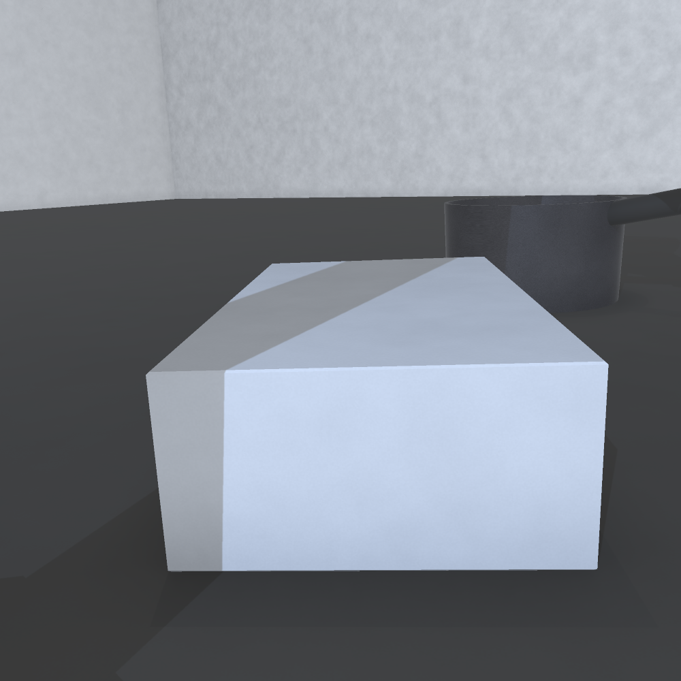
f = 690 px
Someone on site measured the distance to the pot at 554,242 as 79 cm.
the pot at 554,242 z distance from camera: 79 cm
